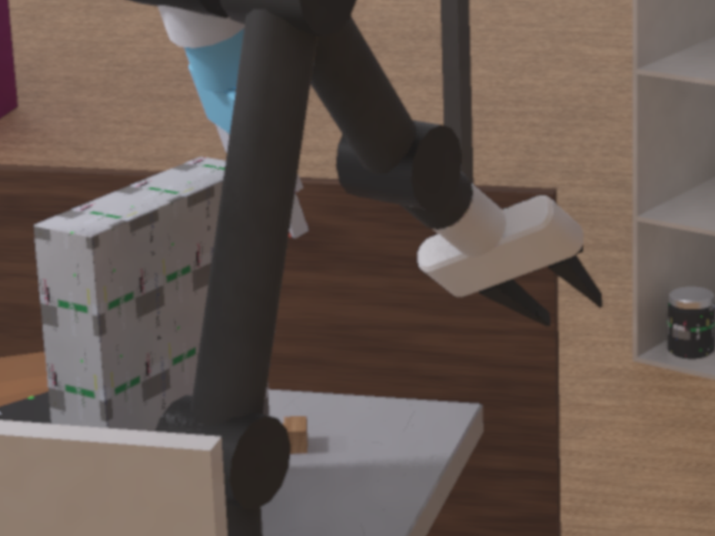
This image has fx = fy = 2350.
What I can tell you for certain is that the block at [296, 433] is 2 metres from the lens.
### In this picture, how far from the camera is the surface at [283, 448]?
The camera is 1.69 metres from the surface at [283, 448].

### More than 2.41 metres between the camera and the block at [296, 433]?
No

